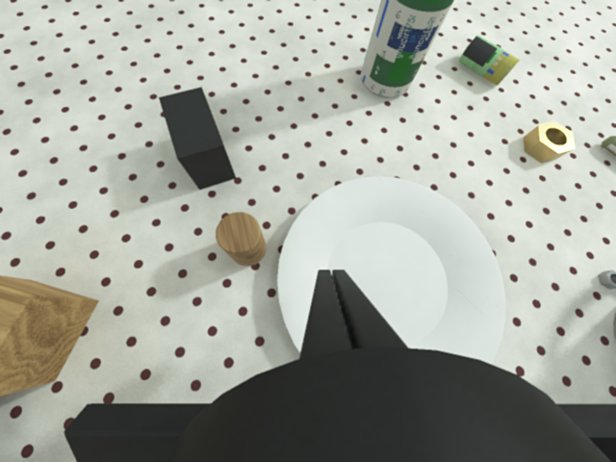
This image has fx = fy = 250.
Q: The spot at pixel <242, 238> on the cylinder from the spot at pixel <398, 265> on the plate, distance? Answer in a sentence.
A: They're about 12.2 centimeters apart.
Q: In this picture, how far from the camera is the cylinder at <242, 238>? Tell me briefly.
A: 16.1 centimeters from the camera.
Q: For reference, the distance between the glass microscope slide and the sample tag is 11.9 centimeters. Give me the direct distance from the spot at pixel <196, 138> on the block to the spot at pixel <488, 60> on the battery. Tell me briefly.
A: Approximately 29.5 centimeters.
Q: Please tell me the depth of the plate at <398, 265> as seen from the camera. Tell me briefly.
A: About 20.1 centimeters.
